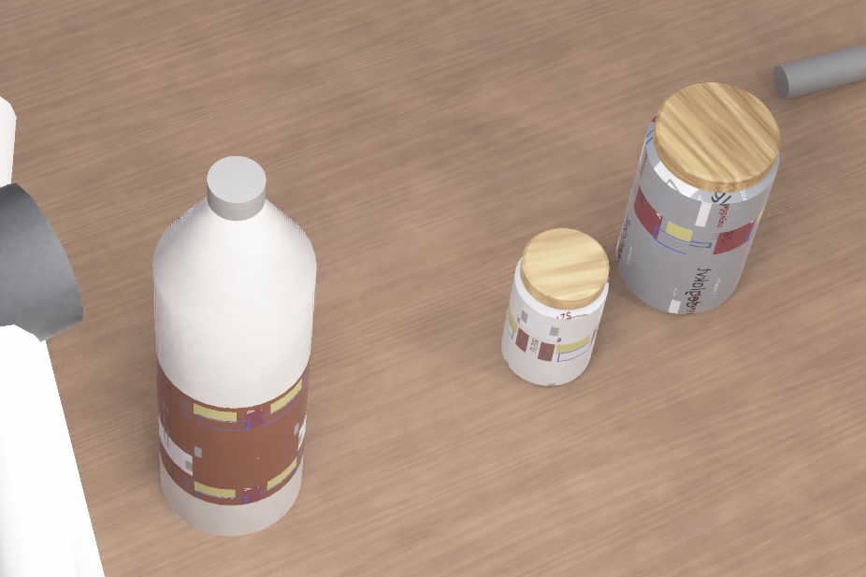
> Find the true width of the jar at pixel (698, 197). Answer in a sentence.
The width across the jar at pixel (698, 197) works out to 0.08 m.
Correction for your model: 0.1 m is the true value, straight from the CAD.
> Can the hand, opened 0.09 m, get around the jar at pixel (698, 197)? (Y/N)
N
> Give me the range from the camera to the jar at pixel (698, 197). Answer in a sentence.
The jar at pixel (698, 197) sits 1.68 m from the camera.
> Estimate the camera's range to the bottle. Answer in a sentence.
The camera sees the bottle at a depth of 1.44 m.
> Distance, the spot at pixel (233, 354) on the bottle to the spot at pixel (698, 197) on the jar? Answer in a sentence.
As the crow flies, the spot at pixel (233, 354) on the bottle to the spot at pixel (698, 197) on the jar is 0.41 m.
